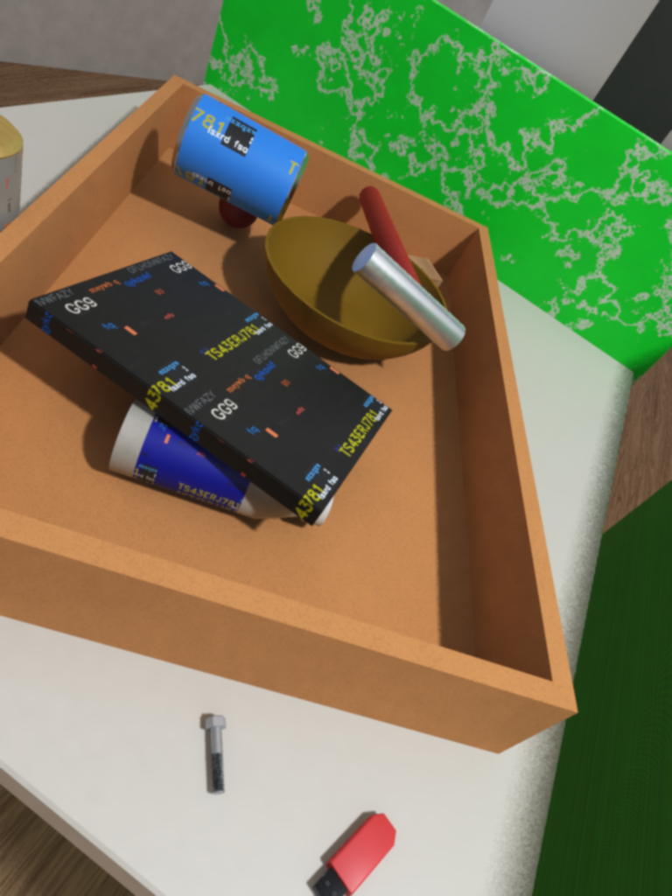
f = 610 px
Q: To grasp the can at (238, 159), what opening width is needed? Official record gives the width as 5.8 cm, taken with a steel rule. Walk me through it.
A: True span ≈ 5.8 cm (given)
So the width is 5.8 cm.
